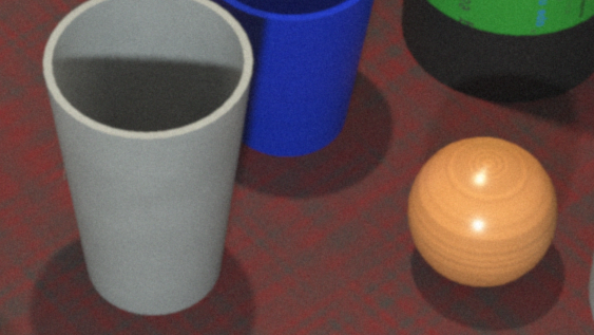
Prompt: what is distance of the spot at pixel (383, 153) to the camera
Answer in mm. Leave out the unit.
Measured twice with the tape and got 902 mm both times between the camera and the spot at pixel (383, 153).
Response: 902

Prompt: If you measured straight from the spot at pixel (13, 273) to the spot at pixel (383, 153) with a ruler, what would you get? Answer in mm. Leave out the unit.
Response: 141

